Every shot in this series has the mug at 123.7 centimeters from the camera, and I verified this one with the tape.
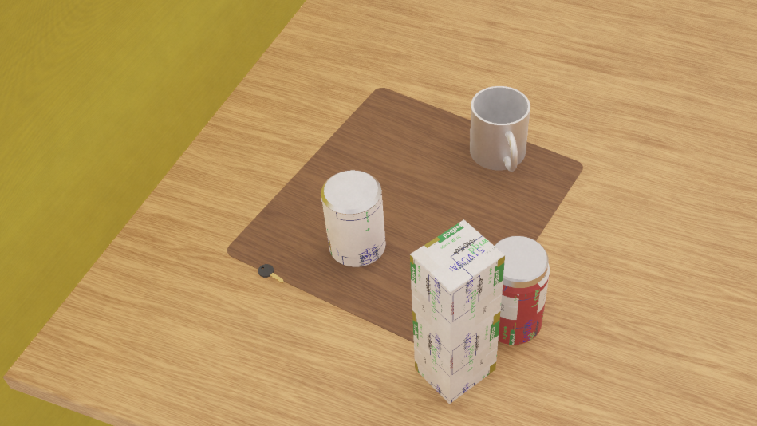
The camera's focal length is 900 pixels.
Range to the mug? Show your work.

Distance ≈ 123.7 cm, as given
Answer: 123.7 cm
